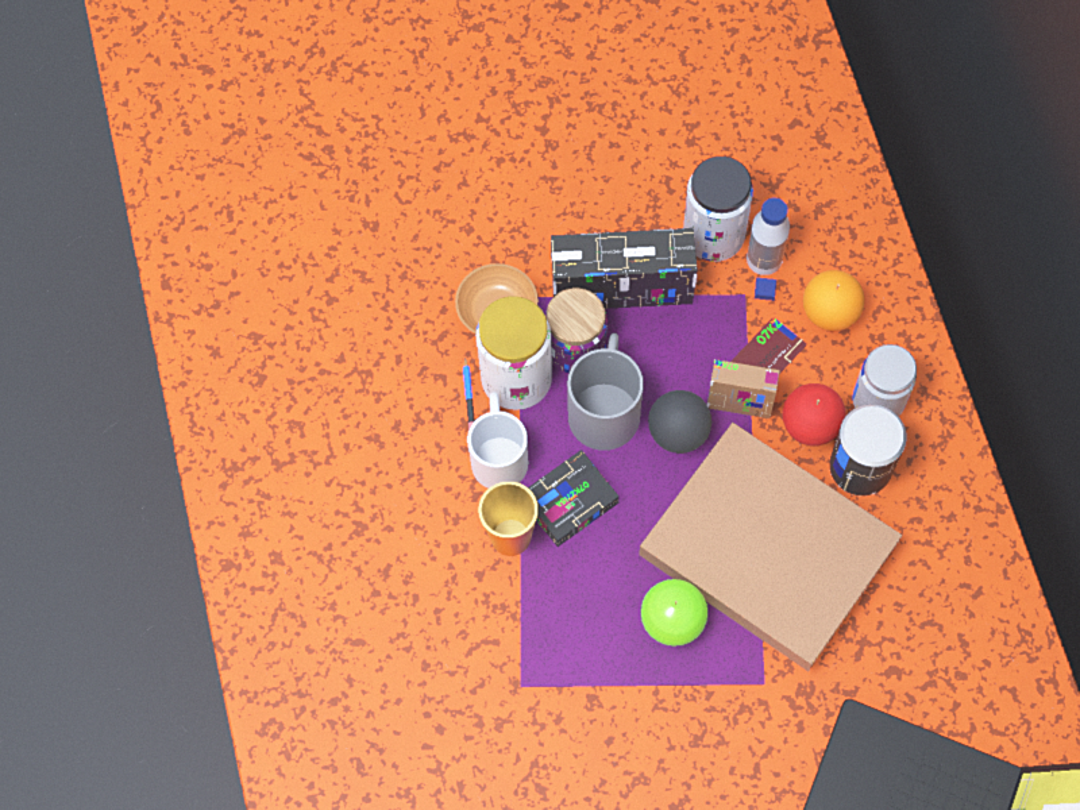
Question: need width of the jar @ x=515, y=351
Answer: 0.08 m or so.

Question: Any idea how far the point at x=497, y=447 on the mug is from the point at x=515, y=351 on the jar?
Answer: My estimate is 0.16 m.

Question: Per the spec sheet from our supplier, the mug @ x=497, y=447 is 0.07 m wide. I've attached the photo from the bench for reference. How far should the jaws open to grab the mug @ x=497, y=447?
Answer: 0.07 m

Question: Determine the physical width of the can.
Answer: 0.07 m wide.

